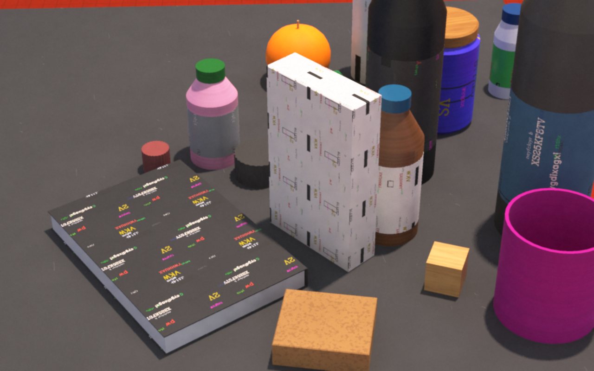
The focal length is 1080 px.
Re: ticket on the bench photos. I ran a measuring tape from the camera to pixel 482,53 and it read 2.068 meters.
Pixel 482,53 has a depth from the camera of 2.068 meters.
